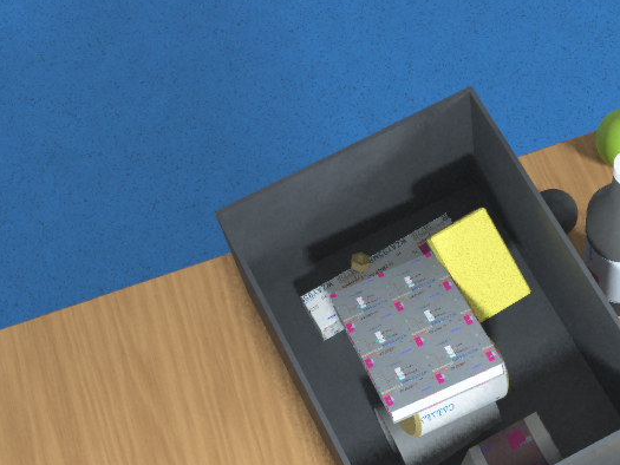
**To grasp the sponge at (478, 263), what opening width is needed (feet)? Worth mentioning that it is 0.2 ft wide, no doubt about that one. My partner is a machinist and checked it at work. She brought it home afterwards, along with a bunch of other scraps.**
0.2 ft

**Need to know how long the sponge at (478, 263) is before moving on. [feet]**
0.3 ft

